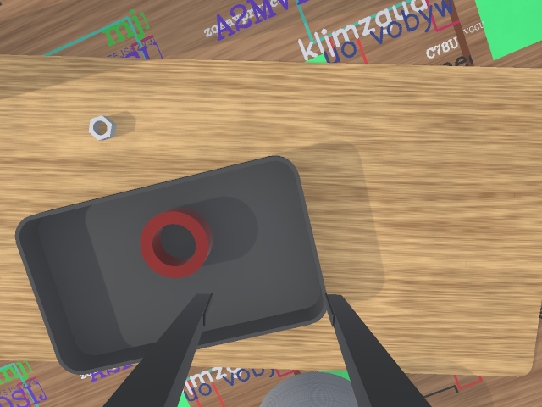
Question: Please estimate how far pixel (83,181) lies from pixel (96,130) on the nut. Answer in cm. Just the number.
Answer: 4.2

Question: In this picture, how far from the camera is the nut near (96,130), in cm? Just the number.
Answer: 27.8

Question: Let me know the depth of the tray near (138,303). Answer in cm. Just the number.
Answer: 30

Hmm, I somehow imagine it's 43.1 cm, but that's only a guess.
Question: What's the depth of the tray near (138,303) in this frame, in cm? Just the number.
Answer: 30

